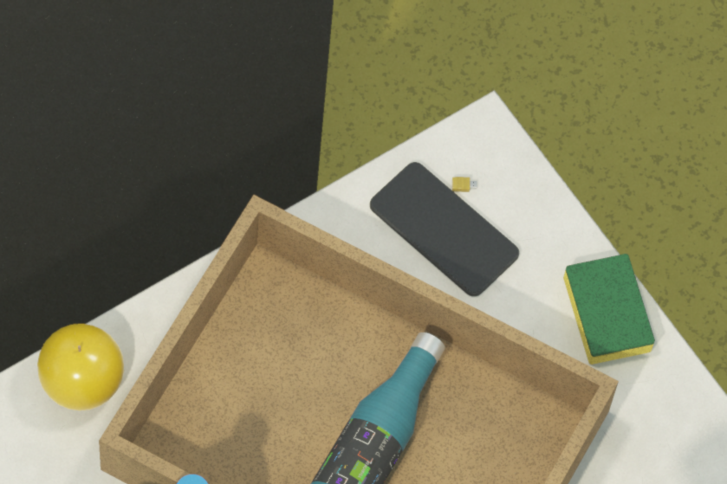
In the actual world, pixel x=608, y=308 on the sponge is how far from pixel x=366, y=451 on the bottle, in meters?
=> Close to 0.3 m.
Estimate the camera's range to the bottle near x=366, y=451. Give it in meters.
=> 3.04 m.
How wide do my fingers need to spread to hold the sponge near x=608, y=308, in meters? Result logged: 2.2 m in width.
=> I think there's been a mix-up: it looks like 0.07 m, not 2.2 m.
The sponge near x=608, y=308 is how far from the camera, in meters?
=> 3.14 m.
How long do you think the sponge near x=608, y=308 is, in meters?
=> Estimated 0.1 m.
